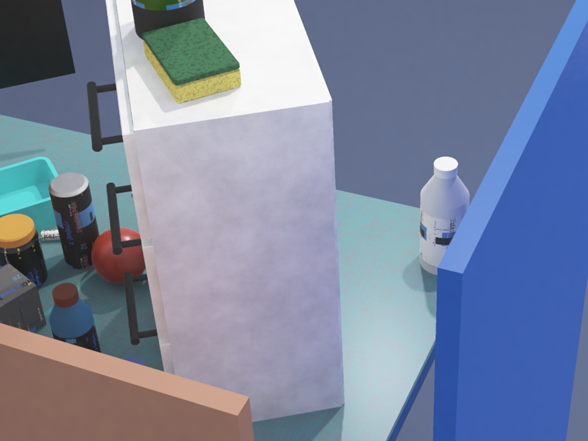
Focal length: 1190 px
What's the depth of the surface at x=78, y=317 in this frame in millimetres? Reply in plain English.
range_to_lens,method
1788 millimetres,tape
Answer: 1788 millimetres.
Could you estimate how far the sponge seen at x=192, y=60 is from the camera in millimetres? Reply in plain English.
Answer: The depth is 1478 millimetres.
